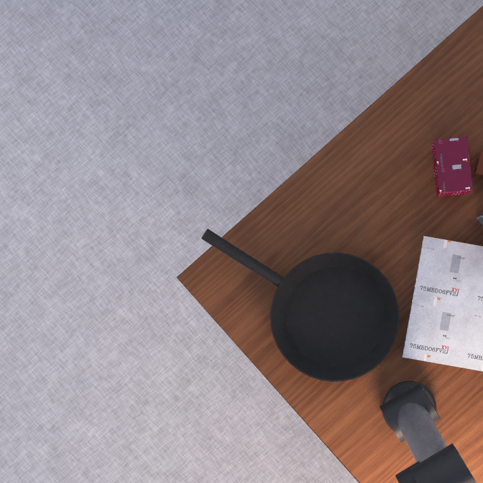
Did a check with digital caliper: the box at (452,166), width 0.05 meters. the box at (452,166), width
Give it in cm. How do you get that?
True size: about 5.0 cm (from the question)
Answer: 5.0 cm
